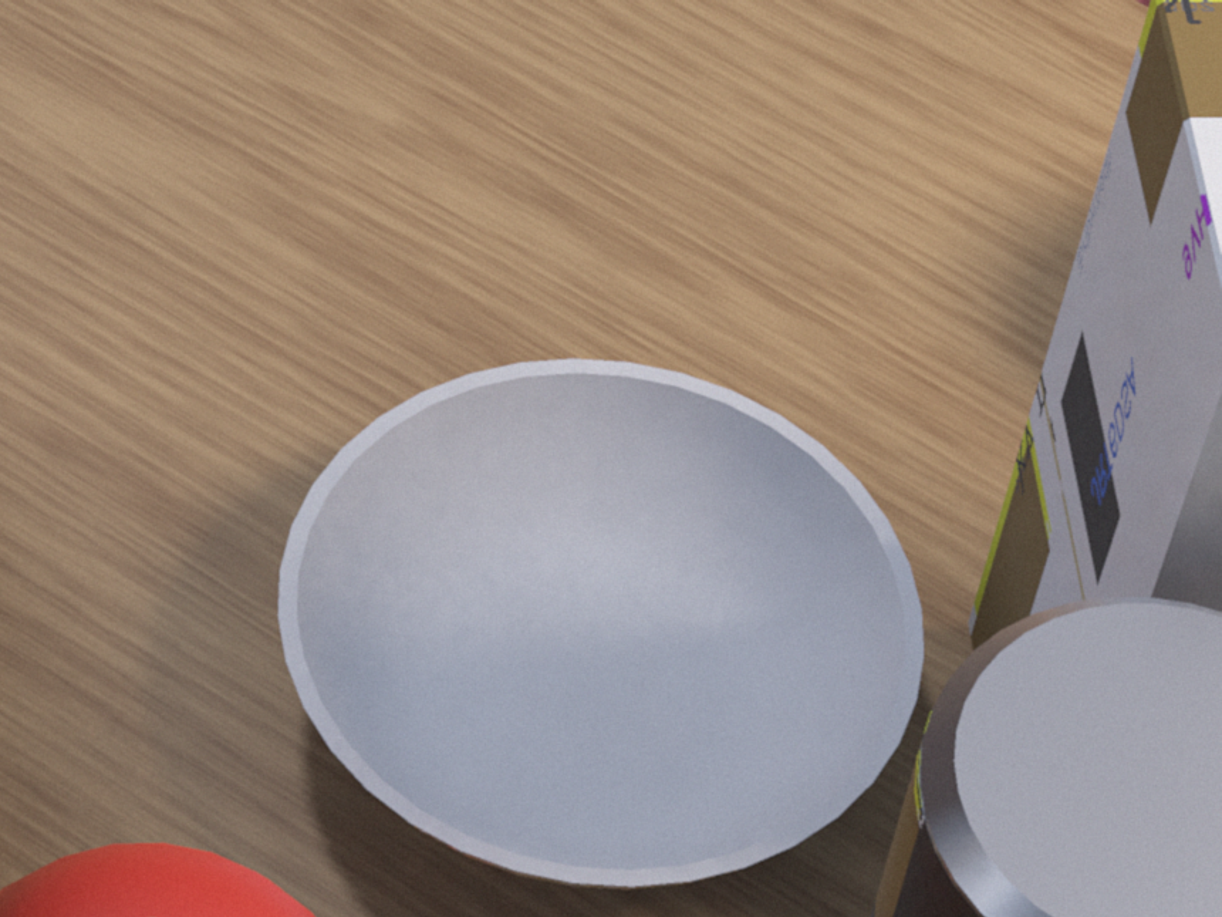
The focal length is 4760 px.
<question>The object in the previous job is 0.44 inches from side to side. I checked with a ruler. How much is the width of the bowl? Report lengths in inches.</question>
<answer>4.1 inches</answer>
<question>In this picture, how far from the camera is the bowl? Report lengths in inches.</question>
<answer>31.3 inches</answer>
